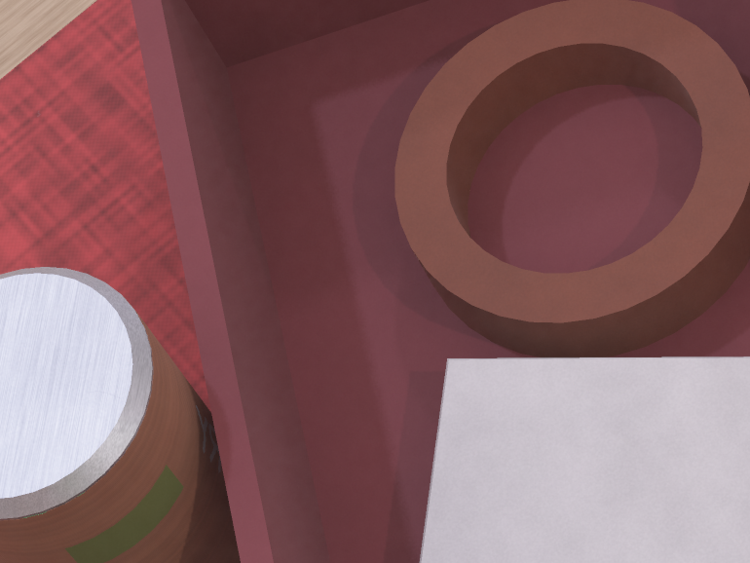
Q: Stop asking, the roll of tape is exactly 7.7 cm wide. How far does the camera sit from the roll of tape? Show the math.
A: Real span ≈ 7.7 cm (as stated)
Opposite edges: (419, 261), (749, 96)
Span in the image = √((749 - 419)² + (261 - 96)²) = 369 px
Focal length ≈ 3650 px
Distance = focal length × real span / span in the image = 3650 × 7.7 / 369 = 76.2 cm
